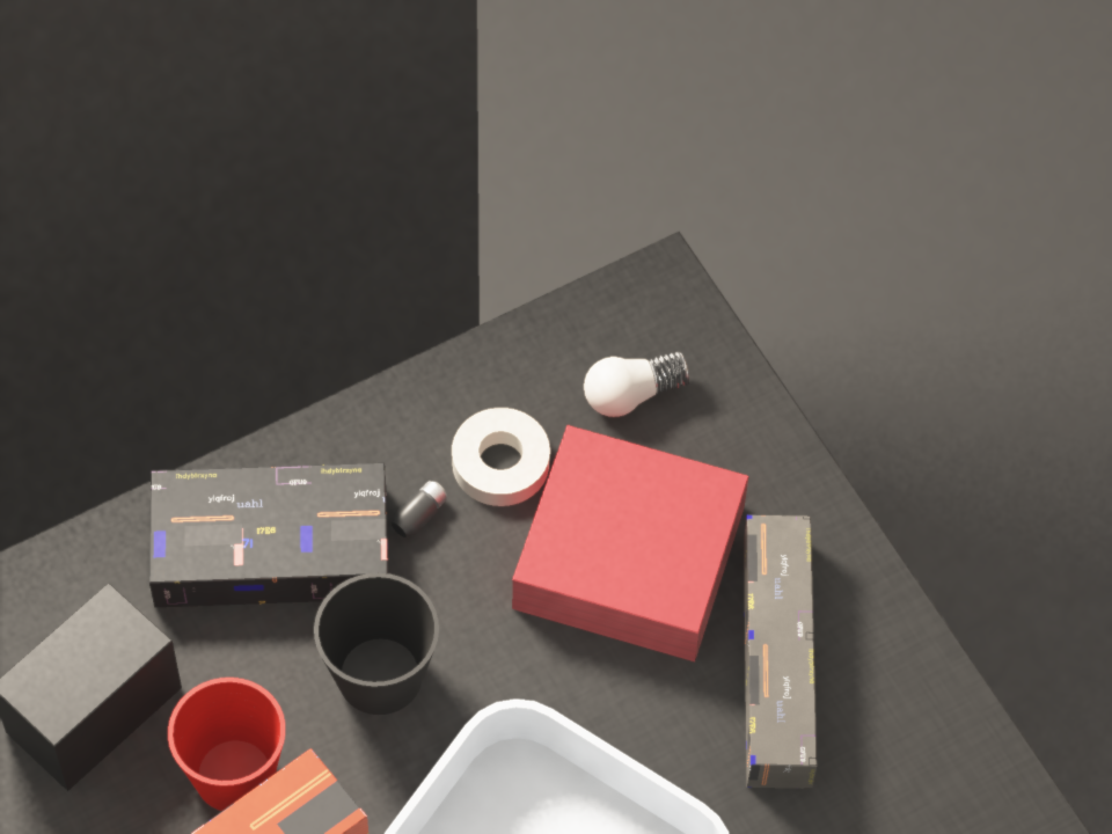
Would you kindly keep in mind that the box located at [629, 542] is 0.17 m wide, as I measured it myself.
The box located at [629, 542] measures 0.17 m across.
